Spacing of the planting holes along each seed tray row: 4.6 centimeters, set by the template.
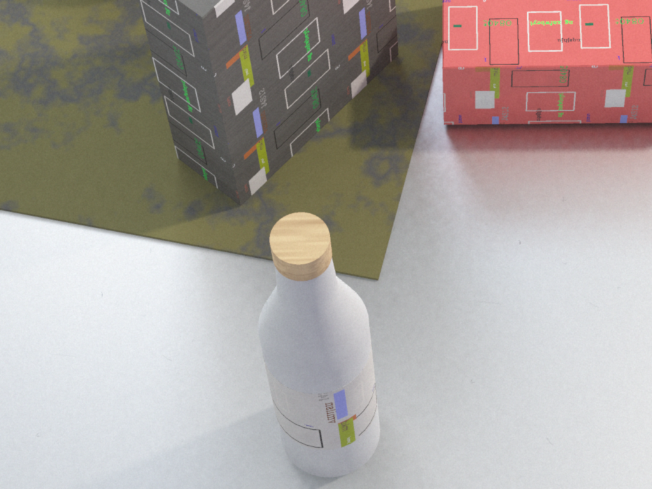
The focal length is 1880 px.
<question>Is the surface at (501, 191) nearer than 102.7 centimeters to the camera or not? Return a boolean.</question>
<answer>False</answer>
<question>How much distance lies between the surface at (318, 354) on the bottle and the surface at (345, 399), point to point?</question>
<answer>Approximately 5.4 centimeters.</answer>
